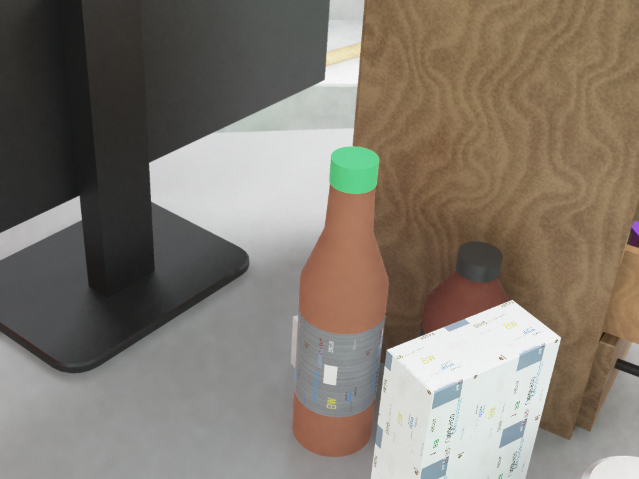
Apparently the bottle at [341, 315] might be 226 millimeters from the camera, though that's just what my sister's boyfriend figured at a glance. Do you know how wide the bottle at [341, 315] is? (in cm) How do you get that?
Depth ≈ 62.2 cm
Endpoints: (298, 299), (386, 304)
Size in the image = √((386 - 298)² + (304 - 299)²) = 88 px
Focal length ≈ 930 px
Real size = depth × size in the image / focal length = 62.2 × 88 / 930 = 5.9 cm
